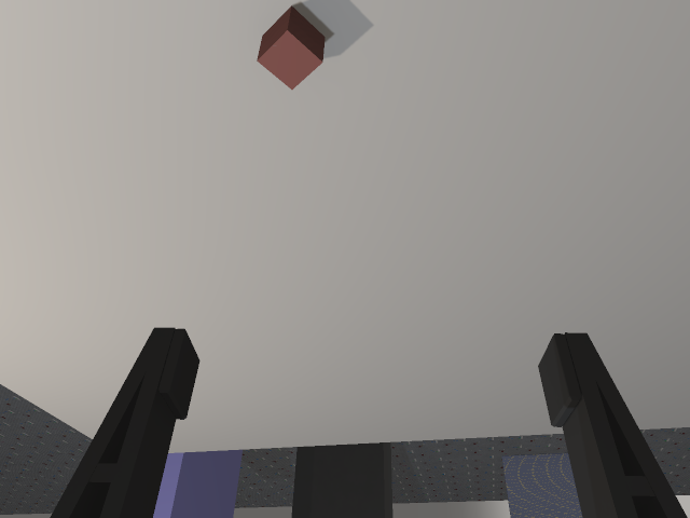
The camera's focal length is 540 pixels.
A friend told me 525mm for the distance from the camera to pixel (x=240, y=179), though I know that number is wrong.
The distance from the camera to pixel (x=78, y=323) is 652mm.
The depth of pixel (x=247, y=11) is 340mm.
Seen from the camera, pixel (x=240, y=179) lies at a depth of 456mm.
